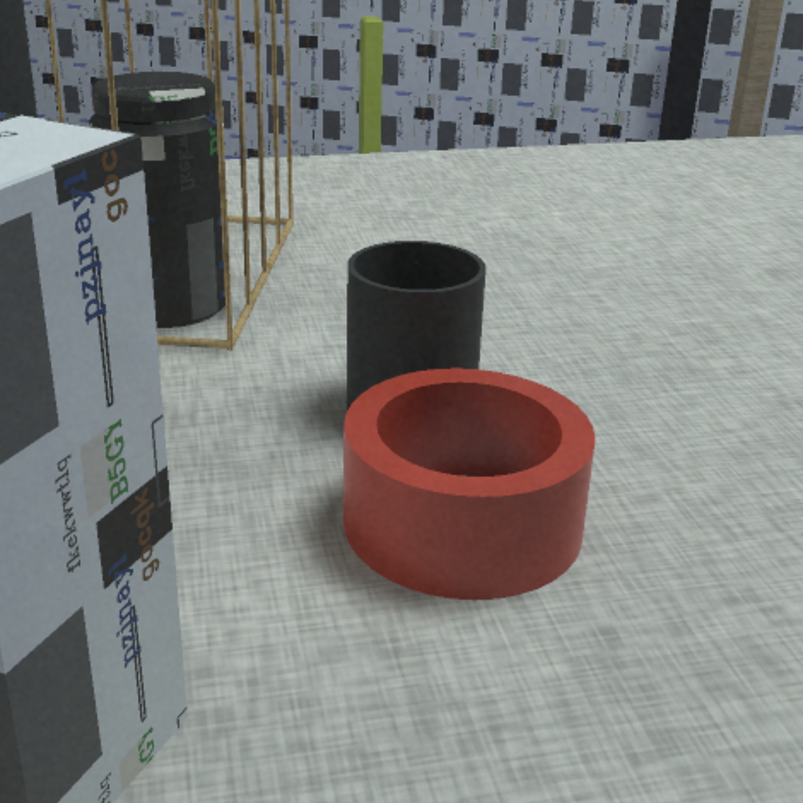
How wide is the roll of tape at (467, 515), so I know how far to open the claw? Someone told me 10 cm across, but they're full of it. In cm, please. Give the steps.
Distance from the camera ≈ 41.9 cm
Edge pixels: (344, 484), (588, 484)
Size in pixels = 588 − 344 = 244 px
Focal length ≈ 1060 px
True size = distance from the camera × size in pixels / focal length = 41.9 × 244 / 1060 = 9.6 cm
